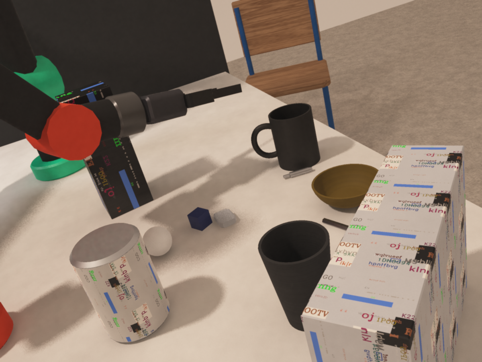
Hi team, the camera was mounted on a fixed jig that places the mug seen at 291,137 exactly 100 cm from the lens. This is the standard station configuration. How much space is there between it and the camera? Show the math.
Depth ≈ 100.0 cm (from the question)
No estimate is needed, so the answer is 100.0 cm.
